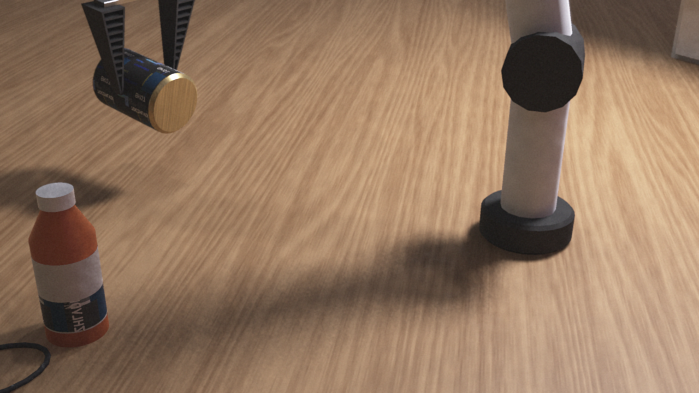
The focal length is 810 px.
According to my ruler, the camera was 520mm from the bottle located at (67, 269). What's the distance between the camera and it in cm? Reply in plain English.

52 cm from the camera.

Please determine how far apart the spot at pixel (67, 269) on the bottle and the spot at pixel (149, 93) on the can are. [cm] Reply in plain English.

22.6 cm

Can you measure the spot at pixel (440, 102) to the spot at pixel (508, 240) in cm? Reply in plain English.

Straight line: 37.2 cm.

